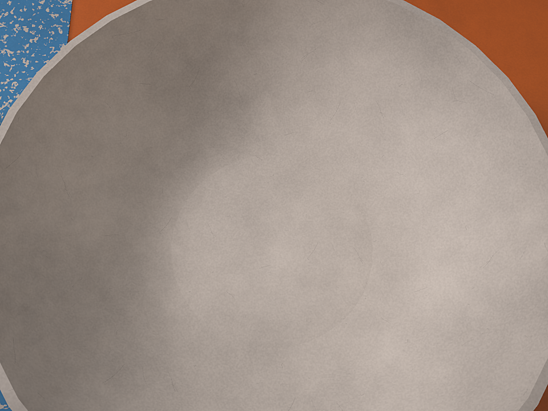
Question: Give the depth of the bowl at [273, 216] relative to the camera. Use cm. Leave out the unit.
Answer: 22.1

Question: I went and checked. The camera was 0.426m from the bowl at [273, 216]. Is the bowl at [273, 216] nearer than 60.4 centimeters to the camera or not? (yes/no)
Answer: yes

